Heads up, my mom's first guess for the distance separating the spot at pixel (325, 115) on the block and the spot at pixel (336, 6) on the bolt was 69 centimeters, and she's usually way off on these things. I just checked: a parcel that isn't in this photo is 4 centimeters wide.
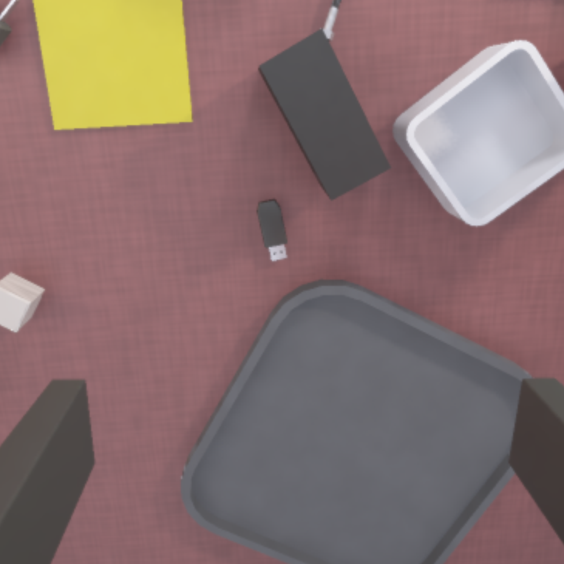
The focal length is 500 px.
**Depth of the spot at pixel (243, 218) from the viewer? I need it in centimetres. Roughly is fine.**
38 centimeters

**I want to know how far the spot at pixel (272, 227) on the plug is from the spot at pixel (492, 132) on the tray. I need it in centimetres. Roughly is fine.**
17 centimeters

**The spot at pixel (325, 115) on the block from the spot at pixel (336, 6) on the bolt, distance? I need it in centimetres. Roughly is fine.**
8 centimeters

